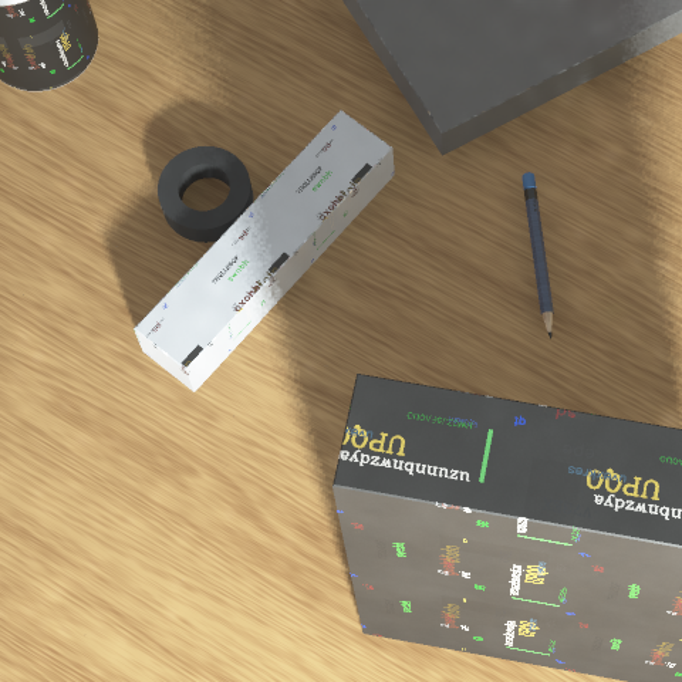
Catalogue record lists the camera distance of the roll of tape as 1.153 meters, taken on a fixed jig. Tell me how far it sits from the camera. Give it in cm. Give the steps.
Depth ≈ 115.3 cm (as stated)
No estimate is needed, so the answer is 115.3 cm.
